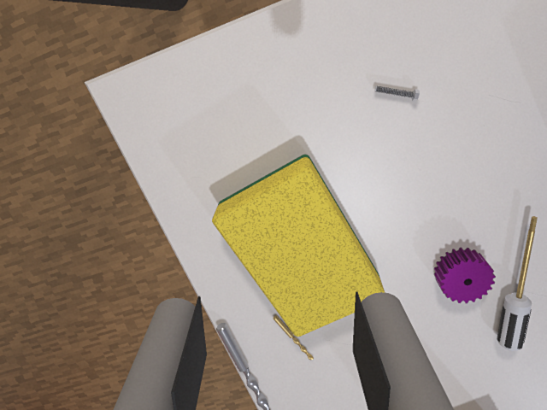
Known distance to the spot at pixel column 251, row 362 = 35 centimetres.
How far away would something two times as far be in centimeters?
70 centimetres
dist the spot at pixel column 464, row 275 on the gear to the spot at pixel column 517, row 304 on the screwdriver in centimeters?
5 centimetres
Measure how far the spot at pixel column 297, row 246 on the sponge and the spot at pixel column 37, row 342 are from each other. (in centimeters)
160 centimetres
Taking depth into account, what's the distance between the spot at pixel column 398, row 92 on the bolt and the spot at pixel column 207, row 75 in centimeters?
12 centimetres
